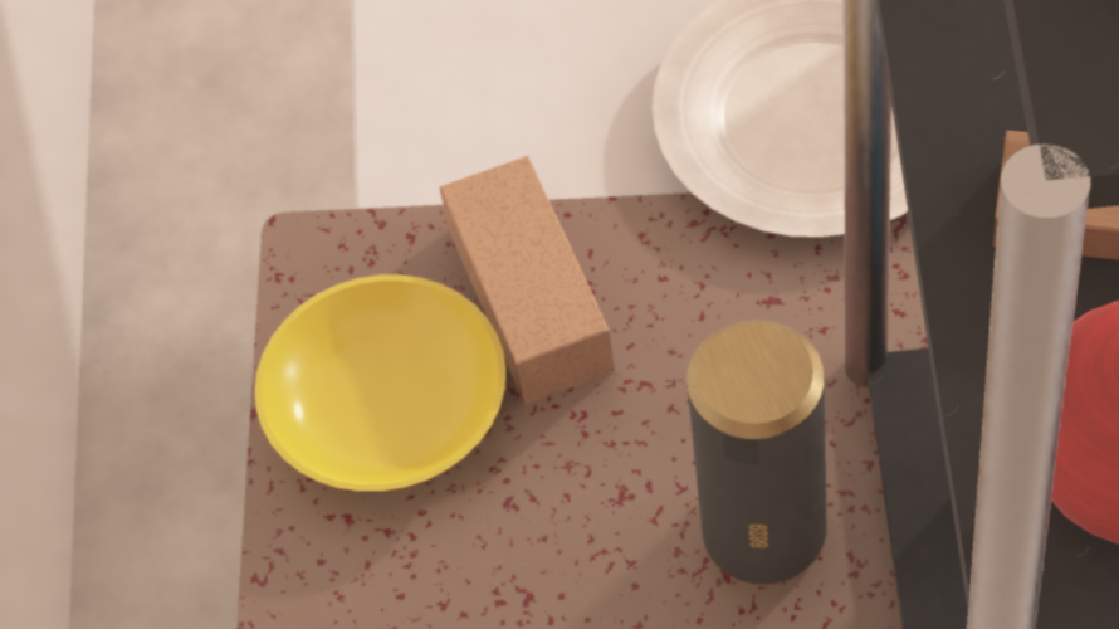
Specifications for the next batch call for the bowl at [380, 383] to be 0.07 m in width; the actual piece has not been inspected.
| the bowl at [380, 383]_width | 0.107 m |
